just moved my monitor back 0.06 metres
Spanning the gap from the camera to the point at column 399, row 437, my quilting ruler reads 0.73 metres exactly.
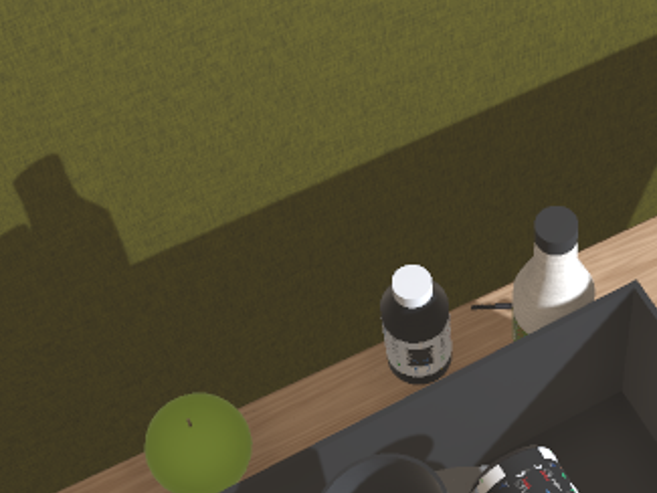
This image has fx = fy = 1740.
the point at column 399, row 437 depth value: 0.73 metres
